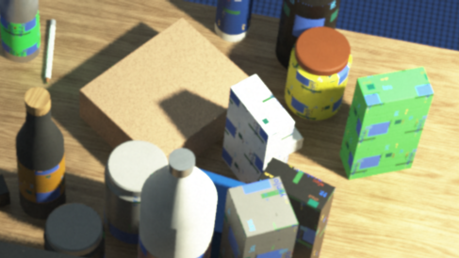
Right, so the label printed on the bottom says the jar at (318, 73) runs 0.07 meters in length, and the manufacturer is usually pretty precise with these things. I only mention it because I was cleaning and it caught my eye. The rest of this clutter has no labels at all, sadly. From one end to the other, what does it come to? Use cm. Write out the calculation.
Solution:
Real span ≈ 7.0 cm (as stated)
No estimate is needed, so the answer is 7.0 cm.
